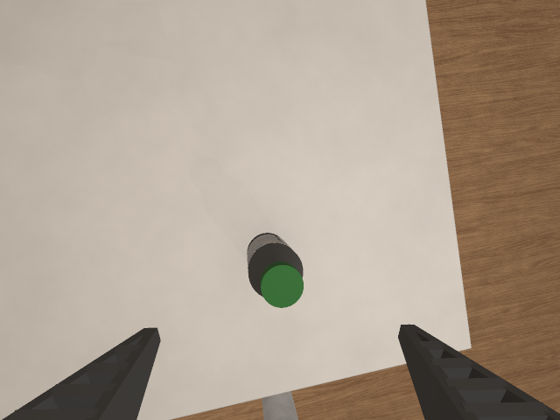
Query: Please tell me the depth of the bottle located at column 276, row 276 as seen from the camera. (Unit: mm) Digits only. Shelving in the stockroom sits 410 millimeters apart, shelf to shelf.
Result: 209
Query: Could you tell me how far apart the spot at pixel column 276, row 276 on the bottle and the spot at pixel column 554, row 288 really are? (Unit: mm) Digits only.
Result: 1767
